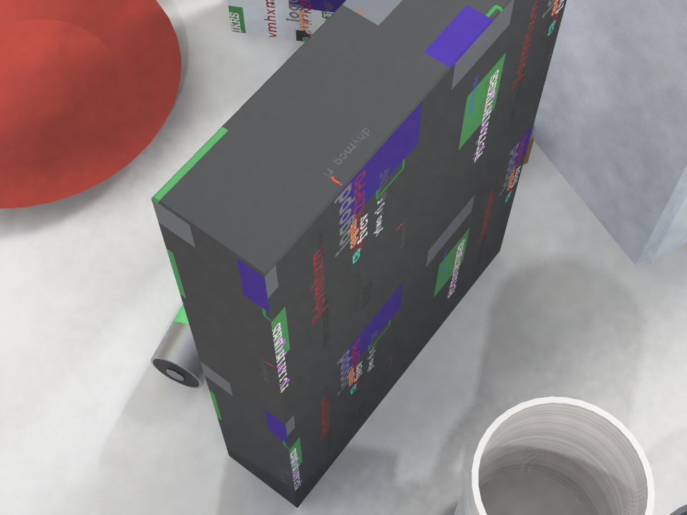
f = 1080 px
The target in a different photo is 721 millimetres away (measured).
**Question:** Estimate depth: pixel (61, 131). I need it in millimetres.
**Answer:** I'd estimate 714 millimetres.

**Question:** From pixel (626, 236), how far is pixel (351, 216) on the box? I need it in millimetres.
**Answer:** Around 322 millimetres.

